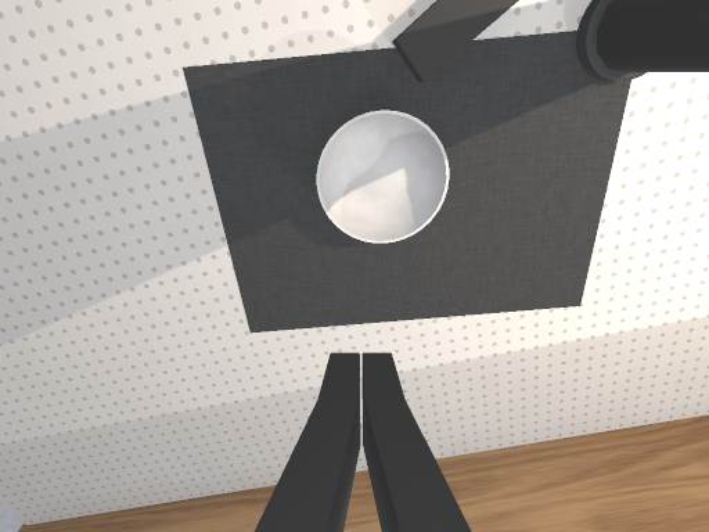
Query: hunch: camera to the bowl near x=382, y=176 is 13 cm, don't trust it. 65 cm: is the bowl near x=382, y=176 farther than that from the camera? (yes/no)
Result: No
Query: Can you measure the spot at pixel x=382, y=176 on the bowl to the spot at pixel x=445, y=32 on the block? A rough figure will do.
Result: 15 cm
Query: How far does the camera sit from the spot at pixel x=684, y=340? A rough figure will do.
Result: 53 cm
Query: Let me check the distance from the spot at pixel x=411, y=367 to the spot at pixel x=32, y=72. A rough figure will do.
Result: 56 cm
